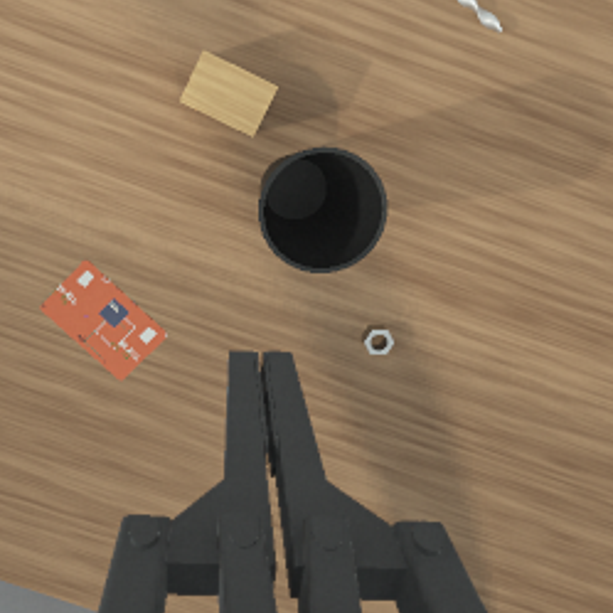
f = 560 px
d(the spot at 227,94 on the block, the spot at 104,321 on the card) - 195 mm
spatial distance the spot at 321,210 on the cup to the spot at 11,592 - 531 mm
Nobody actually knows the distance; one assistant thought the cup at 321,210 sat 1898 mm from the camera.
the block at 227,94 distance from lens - 337 mm
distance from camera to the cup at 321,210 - 405 mm
